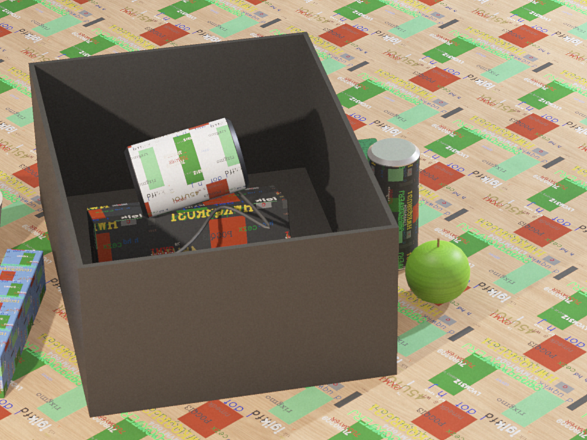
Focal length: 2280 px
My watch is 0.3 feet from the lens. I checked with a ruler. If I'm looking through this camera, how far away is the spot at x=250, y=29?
The spot at x=250, y=29 sits 9.2 feet from the camera.

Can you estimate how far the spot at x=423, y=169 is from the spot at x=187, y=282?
Between the spot at x=187, y=282 and the spot at x=423, y=169, the distance is 1.7 feet.

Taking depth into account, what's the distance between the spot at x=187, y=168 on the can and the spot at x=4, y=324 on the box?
The straight-line distance between the spot at x=187, y=168 on the can and the spot at x=4, y=324 on the box is 0.8 feet.

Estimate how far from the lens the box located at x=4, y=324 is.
Along the camera's viewing axis, the box located at x=4, y=324 is 7.2 feet out.

